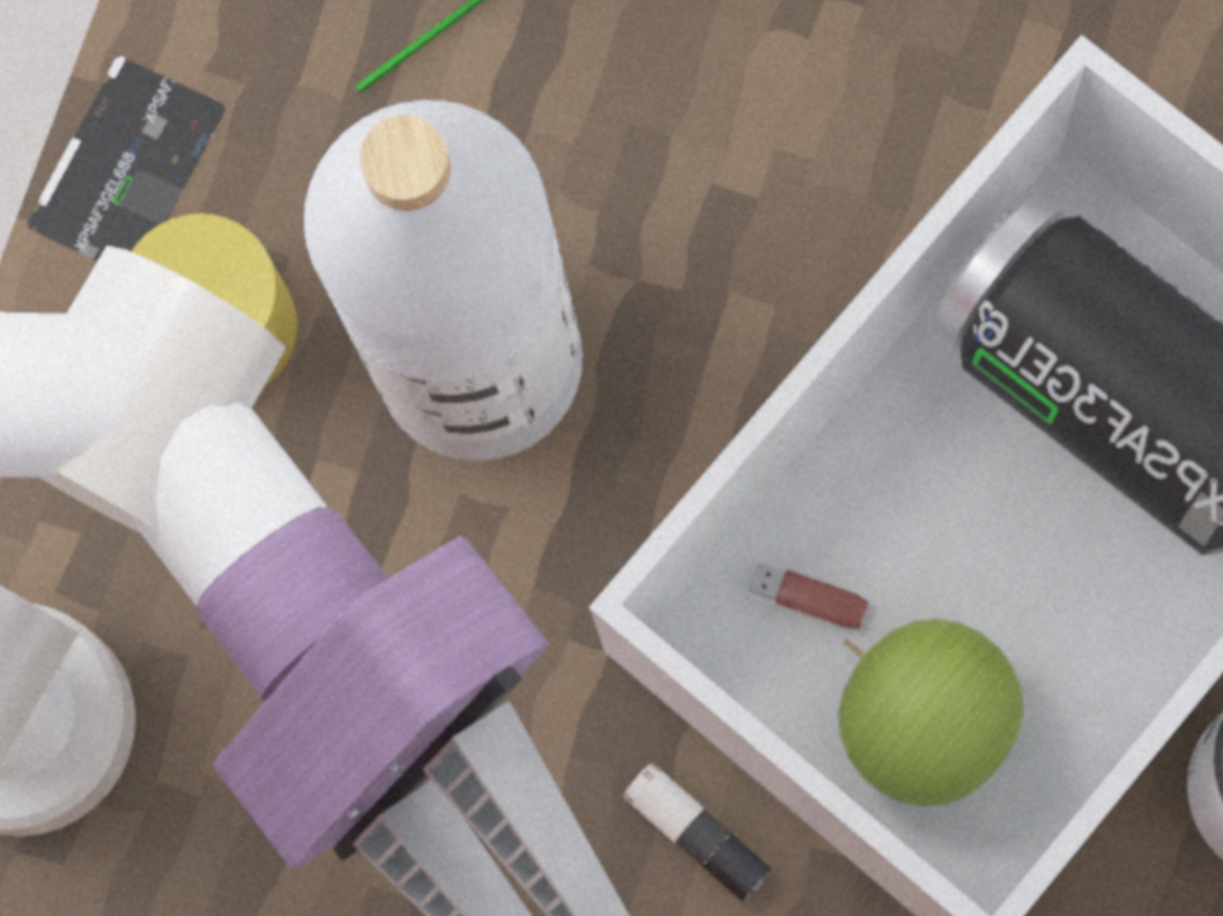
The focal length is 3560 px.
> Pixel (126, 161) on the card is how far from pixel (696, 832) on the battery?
Somewhere around 38 cm.
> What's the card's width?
Looks like 5 cm.
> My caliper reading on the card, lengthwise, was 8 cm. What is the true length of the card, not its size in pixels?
8 cm, going by the figure you gave.
